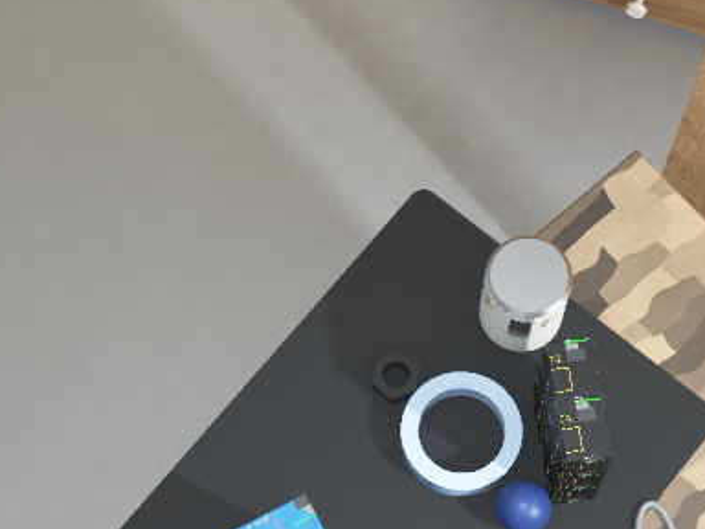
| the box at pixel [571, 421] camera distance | 1.66 meters |
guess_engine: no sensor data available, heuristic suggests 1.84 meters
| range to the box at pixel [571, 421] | 1.66 meters |
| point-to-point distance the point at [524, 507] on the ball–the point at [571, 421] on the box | 0.13 meters |
